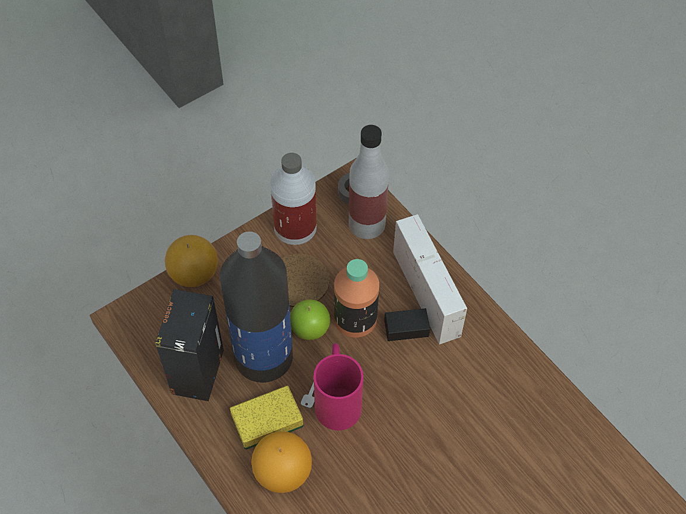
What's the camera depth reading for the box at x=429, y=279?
Around 1.5 metres.
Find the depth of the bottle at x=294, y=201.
Somewhere near 1.54 metres.
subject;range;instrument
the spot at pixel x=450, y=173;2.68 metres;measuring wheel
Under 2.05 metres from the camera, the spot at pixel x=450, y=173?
no
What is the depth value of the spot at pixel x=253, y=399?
That's 1.46 metres.
